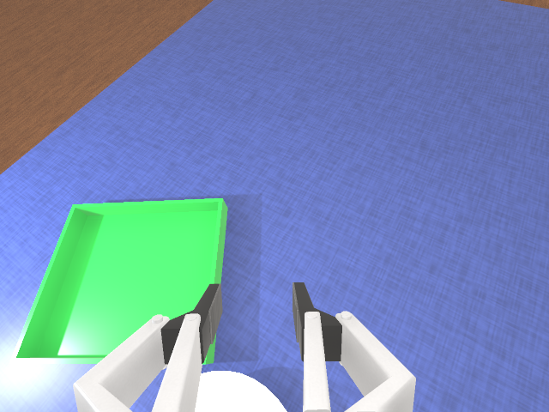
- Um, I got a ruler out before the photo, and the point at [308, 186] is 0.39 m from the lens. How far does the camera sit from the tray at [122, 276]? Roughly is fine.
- 0.35 m
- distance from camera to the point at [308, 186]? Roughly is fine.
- 0.39 m
